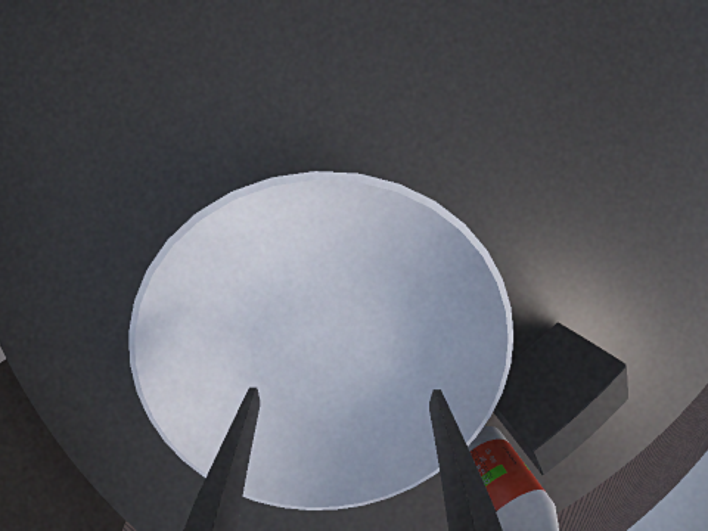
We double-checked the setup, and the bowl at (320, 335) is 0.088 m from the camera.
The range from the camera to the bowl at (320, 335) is 0.088 m.
